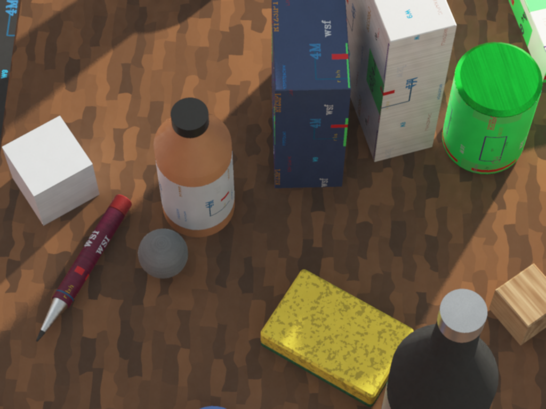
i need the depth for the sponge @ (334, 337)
Approx. 1201 millimetres
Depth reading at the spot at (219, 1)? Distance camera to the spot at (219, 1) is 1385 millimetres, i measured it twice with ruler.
1385 millimetres
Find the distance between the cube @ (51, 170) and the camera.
Approx. 1238 millimetres
